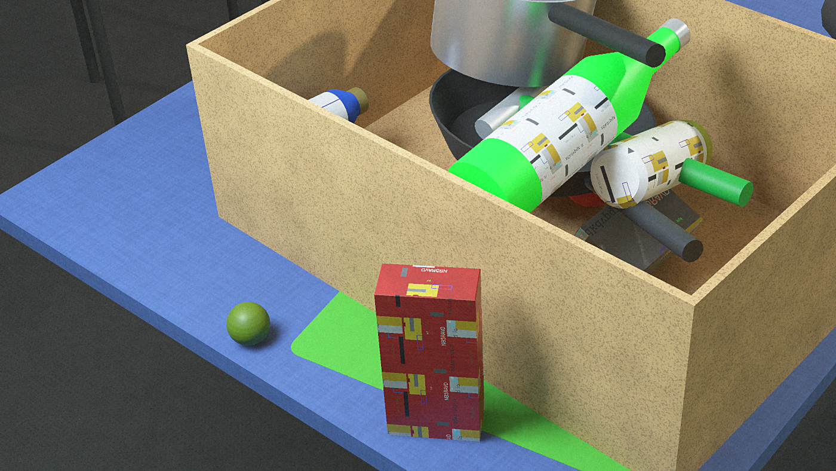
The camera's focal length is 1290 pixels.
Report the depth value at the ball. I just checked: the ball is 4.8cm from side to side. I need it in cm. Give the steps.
Actual span ≈ 4.8 cm (your figure)
Opposite edges: (229, 314), (267, 333)
Span in the image = √((267 - 229)² + (333 - 314)²) = 42 px
Distance = focal length · actual span / span in the image = 1290 · 4.8 / 42 = 147.4 cm
